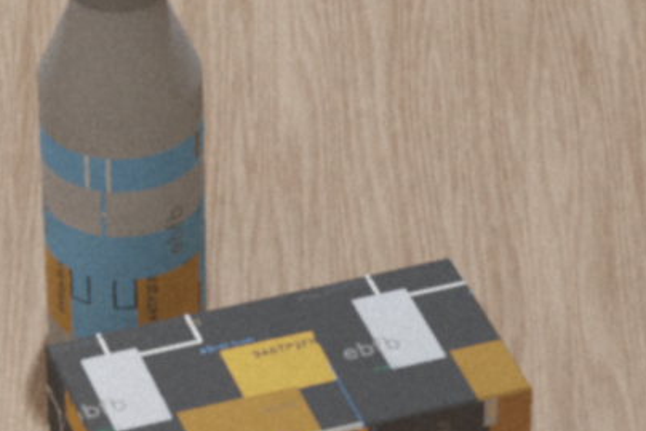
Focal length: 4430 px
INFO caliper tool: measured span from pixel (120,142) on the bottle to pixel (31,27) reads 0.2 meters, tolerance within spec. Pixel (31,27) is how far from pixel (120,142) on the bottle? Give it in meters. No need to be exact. Taking depth into account, pixel (120,142) on the bottle and pixel (31,27) are 0.2 meters apart.
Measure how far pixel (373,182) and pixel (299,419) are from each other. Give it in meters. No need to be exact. A straight line from pixel (373,182) to pixel (299,419) would be 0.2 meters long.
